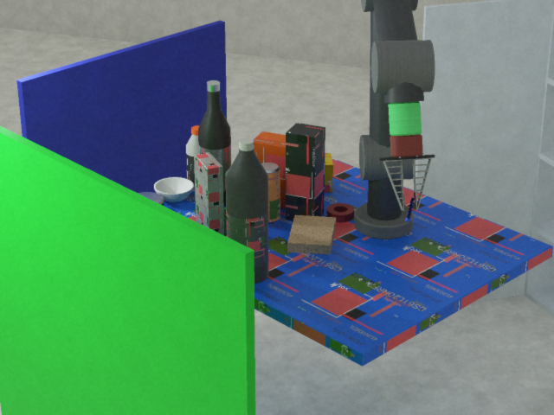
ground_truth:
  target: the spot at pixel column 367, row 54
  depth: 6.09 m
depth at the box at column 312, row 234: 2.93 m
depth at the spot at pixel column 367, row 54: 6.09 m
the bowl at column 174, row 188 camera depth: 3.19 m
